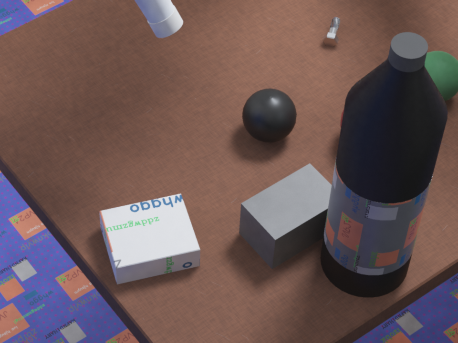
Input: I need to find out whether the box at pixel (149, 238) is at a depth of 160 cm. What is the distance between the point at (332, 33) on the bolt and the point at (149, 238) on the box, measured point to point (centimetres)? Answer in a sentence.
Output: The Euclidean distance from the point at (332, 33) on the bolt to the point at (149, 238) on the box measures 36.3 cm.
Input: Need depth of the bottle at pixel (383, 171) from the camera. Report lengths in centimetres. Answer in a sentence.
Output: Relative to the camera, the bottle at pixel (383, 171) sits at a depth of 108.4 cm.
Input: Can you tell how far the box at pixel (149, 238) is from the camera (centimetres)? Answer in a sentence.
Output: In camera coordinates, the box at pixel (149, 238) has a depth of 125.1 cm.
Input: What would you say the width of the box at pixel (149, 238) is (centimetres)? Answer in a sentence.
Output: Width-wise, the box at pixel (149, 238) comes in at 8.8 cm.
